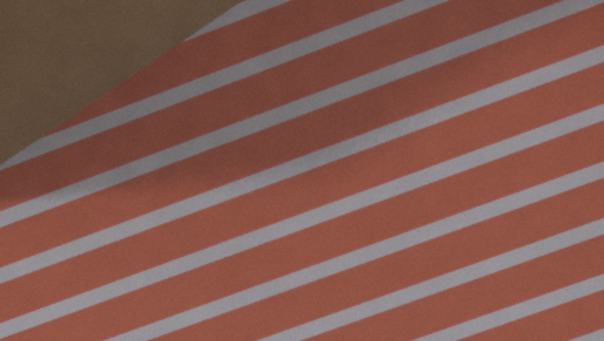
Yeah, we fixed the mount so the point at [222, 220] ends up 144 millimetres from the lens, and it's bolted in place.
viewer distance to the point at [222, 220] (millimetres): 144
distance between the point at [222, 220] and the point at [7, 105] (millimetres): 49
